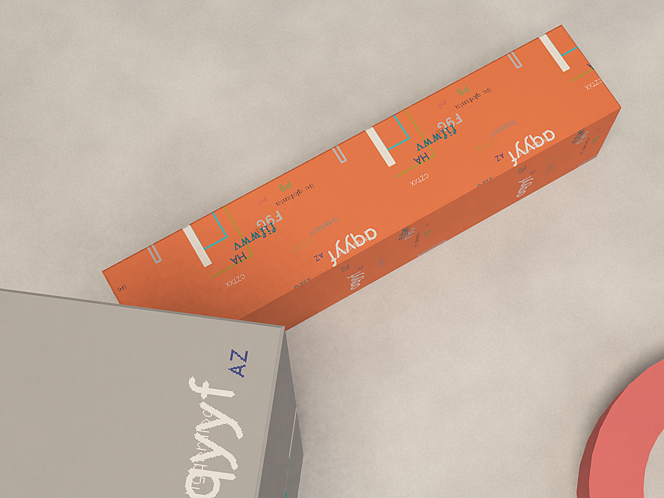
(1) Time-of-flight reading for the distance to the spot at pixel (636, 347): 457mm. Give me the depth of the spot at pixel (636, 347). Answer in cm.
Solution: 45.7 centimeters
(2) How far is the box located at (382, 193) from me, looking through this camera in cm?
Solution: 42.7 centimeters
